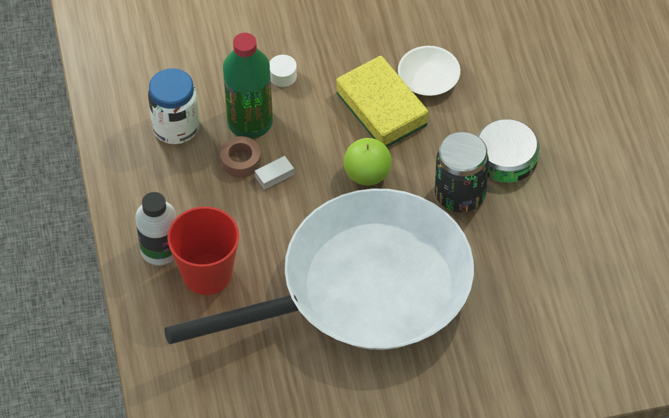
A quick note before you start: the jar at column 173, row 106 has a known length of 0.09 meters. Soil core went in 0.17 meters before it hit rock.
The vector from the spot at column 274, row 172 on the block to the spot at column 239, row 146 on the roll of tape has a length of 0.06 meters.
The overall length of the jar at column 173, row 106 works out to 0.09 meters.
